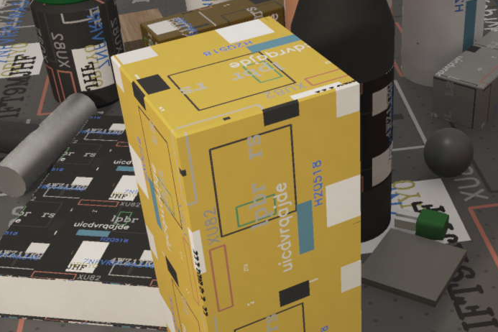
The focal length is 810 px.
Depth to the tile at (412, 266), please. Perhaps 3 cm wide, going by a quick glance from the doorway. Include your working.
True size ≈ 5.3 cm
Endpoints: (371, 252), (452, 279)
Size in pixels = √((452 - 371)² + (279 - 252)²) = 85 px
Distance = focal length × true size / size in pixels = 810 × 5.3 / 85 = 50.5 cm
